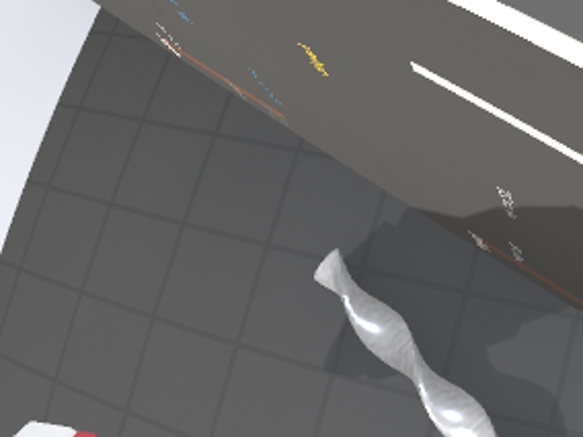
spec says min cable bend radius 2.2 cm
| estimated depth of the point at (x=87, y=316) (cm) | 11.6 |
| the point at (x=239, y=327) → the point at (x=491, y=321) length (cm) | 3.6 |
